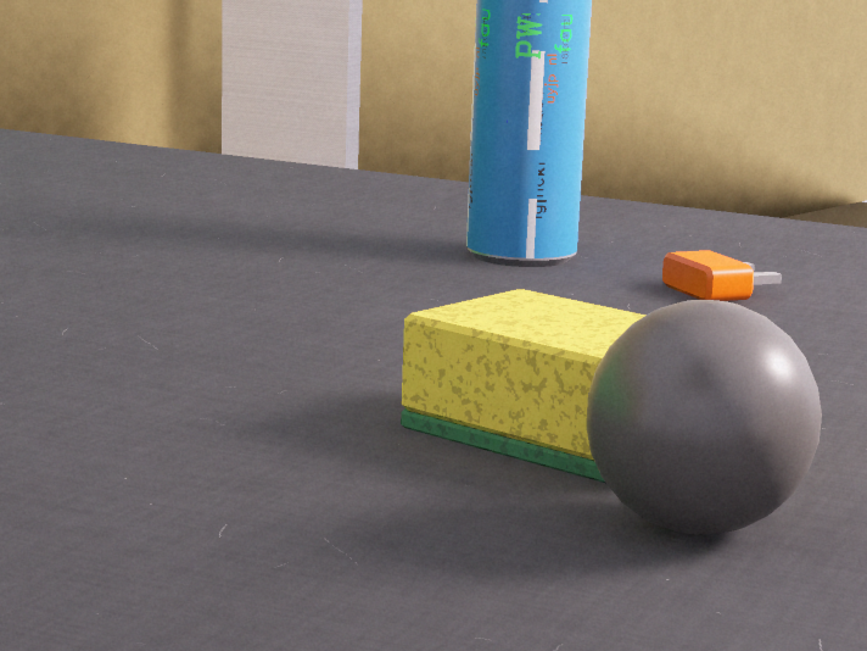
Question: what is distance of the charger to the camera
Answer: about 86.4 centimeters

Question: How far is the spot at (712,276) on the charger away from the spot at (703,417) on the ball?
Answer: about 34.3 centimeters

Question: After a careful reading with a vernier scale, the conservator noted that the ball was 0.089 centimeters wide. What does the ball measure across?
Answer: 0.089 centimeters can't be right. It looks like about 6.5 centimeters.

